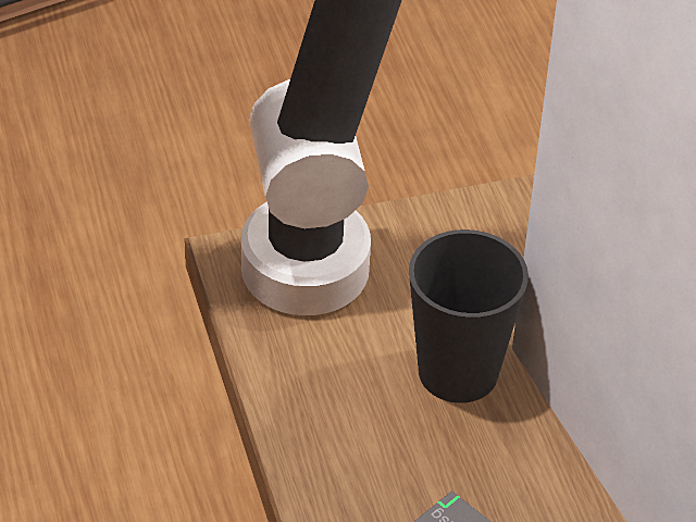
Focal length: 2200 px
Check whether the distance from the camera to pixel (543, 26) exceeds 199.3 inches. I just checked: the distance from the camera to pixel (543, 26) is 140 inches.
no
